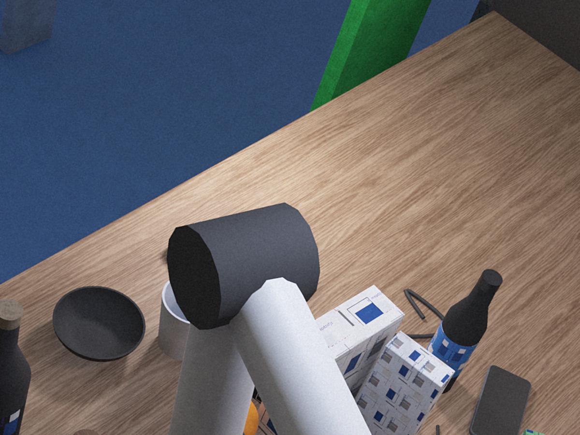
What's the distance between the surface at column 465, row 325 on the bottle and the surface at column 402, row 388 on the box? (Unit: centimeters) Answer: 14.8
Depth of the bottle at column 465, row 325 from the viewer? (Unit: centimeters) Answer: 172.8
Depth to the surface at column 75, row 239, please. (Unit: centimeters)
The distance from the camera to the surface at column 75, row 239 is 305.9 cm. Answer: 305.9
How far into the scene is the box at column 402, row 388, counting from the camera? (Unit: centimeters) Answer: 164.3
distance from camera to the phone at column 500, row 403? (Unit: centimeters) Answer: 183.8
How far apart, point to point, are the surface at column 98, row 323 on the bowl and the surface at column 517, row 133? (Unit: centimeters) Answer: 96.3
